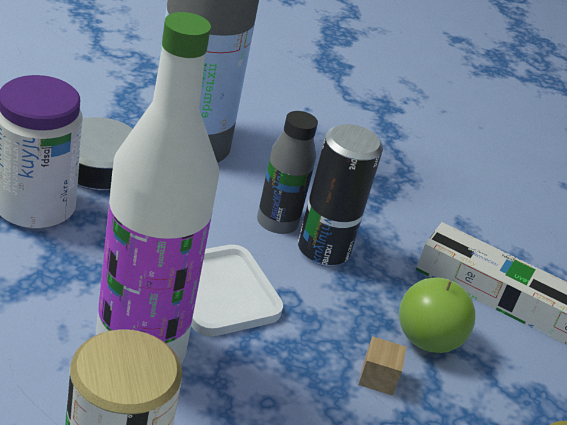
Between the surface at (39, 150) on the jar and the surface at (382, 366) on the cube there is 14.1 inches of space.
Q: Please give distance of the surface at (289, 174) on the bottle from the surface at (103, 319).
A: About 10 inches.
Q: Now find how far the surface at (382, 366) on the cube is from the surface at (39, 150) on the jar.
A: 14.1 inches.
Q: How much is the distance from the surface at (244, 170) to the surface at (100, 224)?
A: About 7.5 inches.
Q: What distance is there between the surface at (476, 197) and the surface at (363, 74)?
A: About 10.6 inches.
